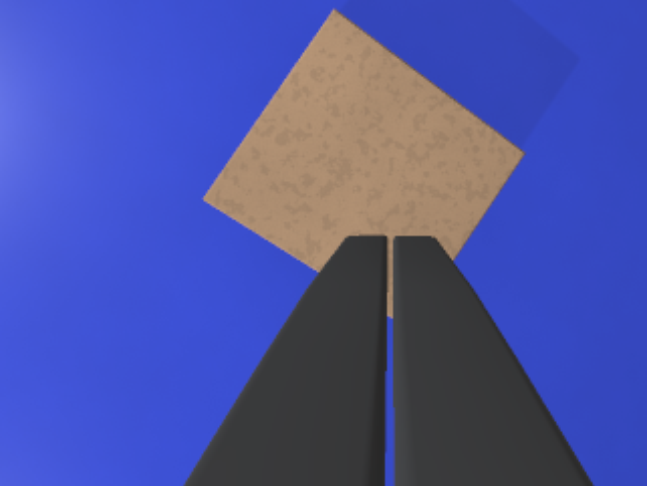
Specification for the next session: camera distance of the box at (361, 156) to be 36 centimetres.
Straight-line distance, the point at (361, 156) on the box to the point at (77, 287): 11.7 centimetres.
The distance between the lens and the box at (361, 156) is 18.4 centimetres.
